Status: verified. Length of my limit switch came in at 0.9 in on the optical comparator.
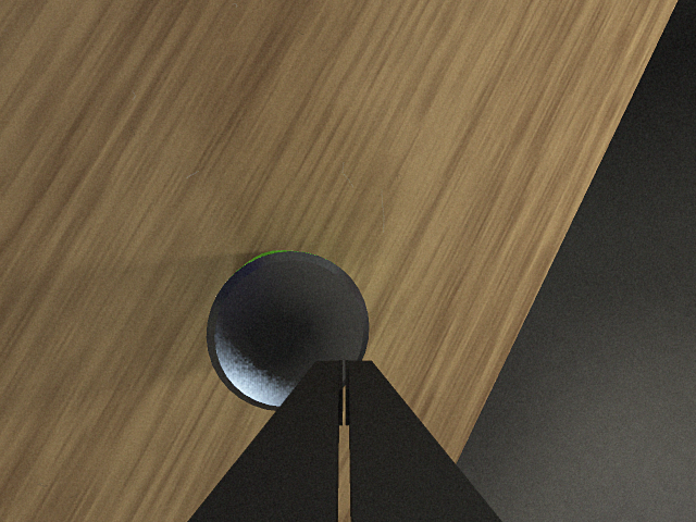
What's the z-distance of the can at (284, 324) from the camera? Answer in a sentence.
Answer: In camera coordinates, the can at (284, 324) has a depth of 6.3 in.
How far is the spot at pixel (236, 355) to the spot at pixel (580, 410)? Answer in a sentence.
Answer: The Euclidean distance from the spot at pixel (236, 355) to the spot at pixel (580, 410) measures 68.6 in.
